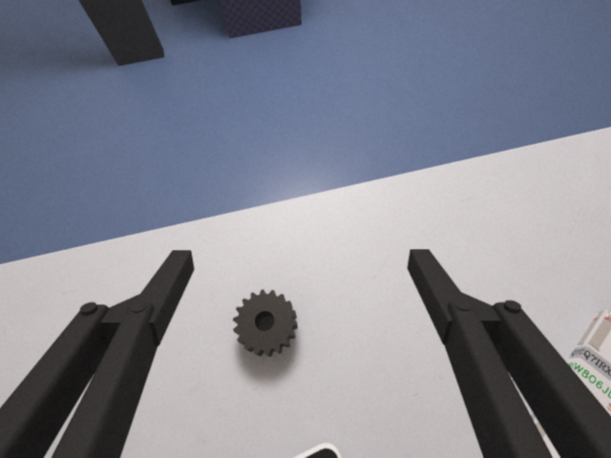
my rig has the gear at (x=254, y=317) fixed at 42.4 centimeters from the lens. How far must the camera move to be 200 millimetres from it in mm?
224 millimetres
